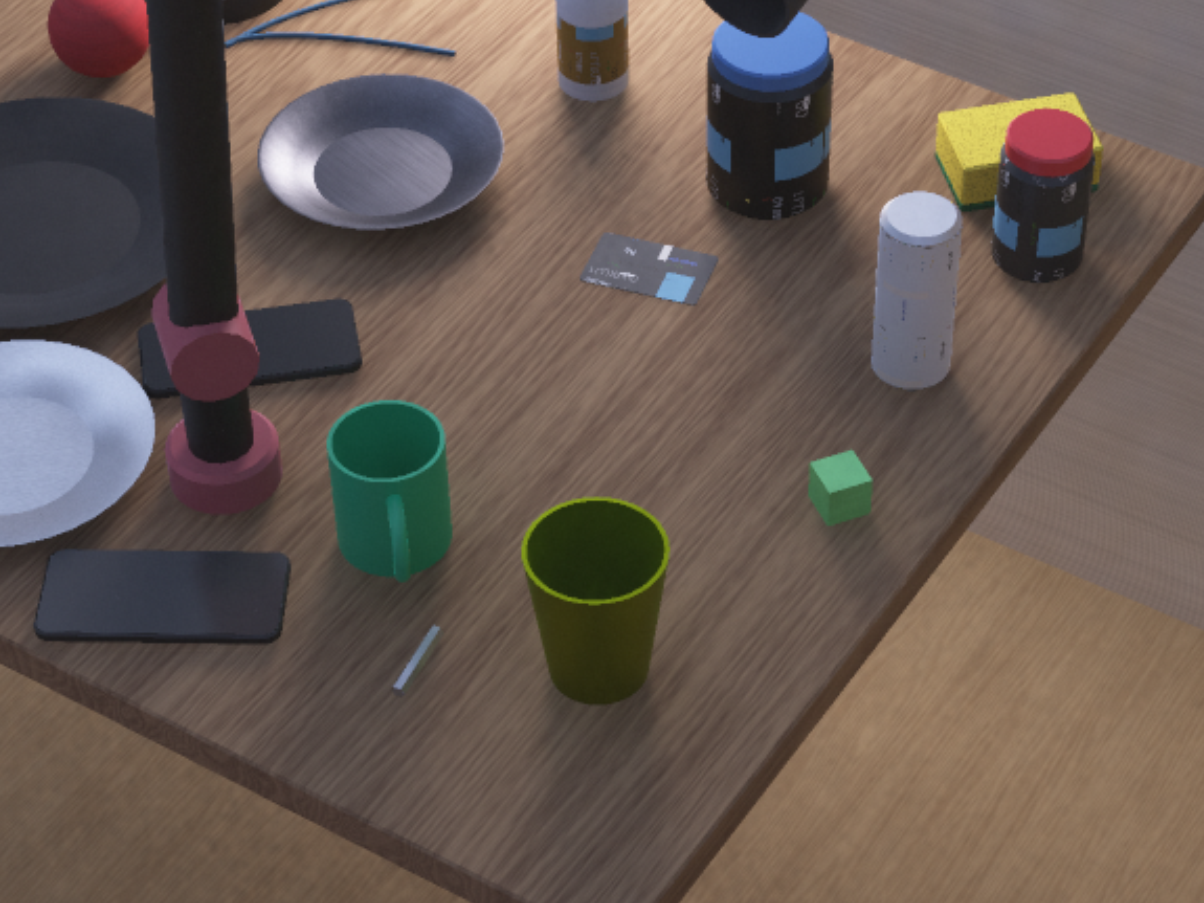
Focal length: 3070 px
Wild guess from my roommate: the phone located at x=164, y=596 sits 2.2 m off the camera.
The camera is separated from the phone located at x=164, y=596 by 1.9 m.
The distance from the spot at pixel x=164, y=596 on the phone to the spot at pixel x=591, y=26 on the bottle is 0.6 m.
